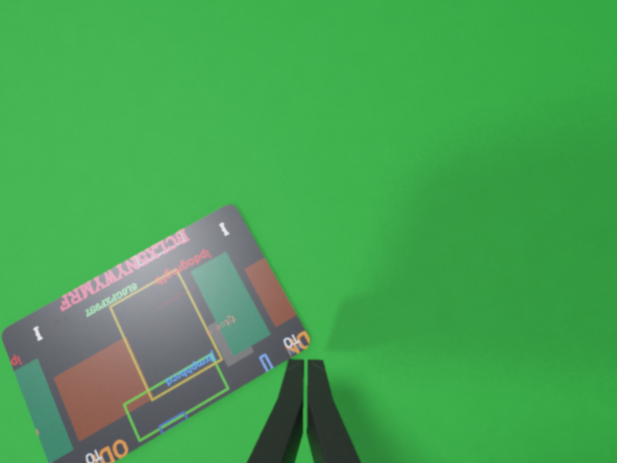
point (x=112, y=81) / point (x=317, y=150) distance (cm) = 8.1
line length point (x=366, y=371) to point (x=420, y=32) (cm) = 12
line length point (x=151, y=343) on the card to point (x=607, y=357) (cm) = 13.7
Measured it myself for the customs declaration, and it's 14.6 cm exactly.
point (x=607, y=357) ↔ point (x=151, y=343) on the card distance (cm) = 14.6
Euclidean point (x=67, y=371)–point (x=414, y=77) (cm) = 16
